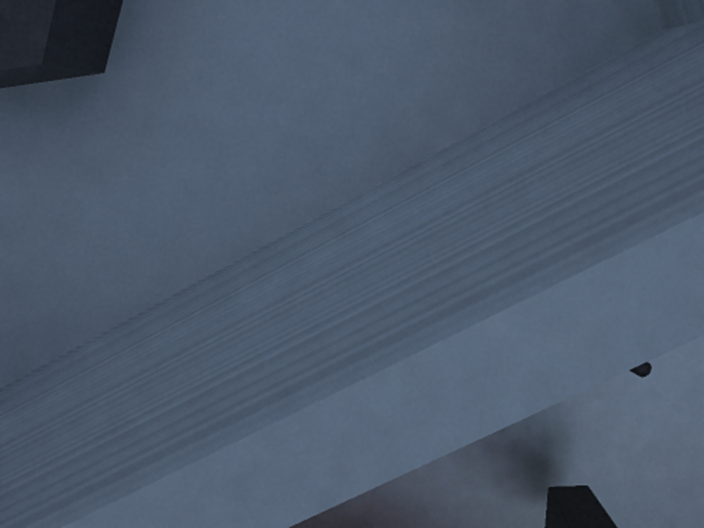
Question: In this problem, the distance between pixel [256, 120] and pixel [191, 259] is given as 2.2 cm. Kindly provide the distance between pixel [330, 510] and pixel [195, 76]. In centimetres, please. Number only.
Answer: 7.4

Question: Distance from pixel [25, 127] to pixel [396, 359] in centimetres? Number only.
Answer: 6.8

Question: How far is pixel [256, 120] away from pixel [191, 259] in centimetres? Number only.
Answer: 2.2

